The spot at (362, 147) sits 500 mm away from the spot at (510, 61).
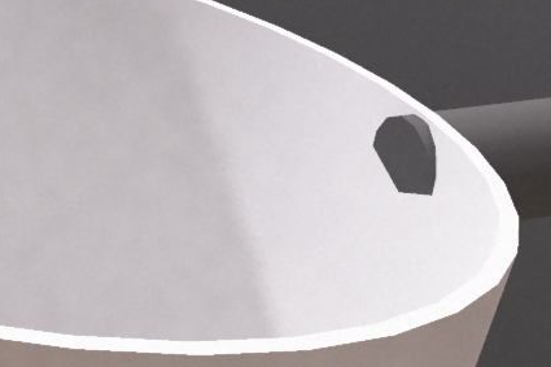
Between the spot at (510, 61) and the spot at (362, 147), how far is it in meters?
0.5 m
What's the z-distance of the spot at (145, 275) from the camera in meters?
approximately 0.378 m
